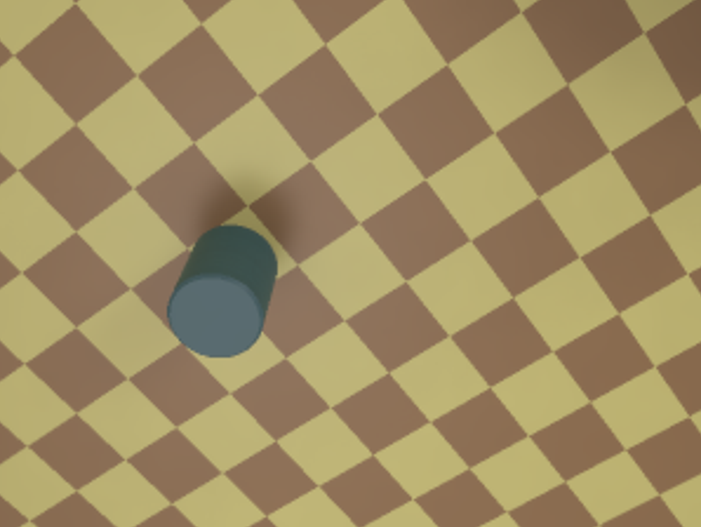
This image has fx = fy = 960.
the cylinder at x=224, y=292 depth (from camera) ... 292 mm
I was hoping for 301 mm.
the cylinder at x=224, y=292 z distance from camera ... 292 mm
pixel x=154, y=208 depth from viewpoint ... 324 mm
